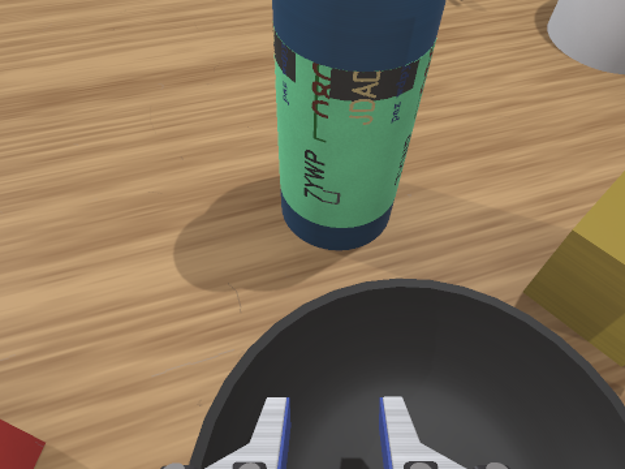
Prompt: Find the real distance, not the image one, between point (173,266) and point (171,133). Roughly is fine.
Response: ~7 cm

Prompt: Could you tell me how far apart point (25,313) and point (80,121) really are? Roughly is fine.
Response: Roughly 10 cm in a straight line.

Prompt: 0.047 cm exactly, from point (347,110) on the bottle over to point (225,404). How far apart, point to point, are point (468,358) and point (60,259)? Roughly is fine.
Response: roughly 15 cm

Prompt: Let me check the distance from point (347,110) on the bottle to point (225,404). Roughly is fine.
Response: Roughly 8 cm. The 0.047 cm figure must have the wrong number or unit.

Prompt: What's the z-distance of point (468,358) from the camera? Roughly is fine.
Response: Roughly 15 cm.

